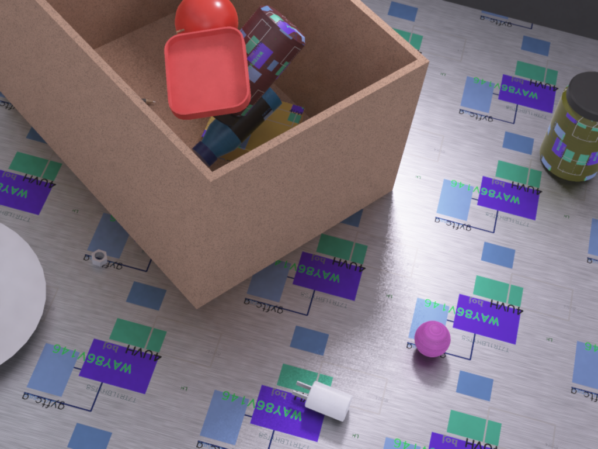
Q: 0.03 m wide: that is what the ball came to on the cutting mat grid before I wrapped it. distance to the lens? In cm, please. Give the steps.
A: Actual size = 3.0 cm (given)
Endpoints: (419, 326), (444, 351)
Size in pixels = √((444 - 419)² + (351 - 326)²) = 35 px
Focal length ≈ 1290 px
Depth = focal length · actual size / size in pixels = 1290 · 3.0 / 35 = 110.6 cm
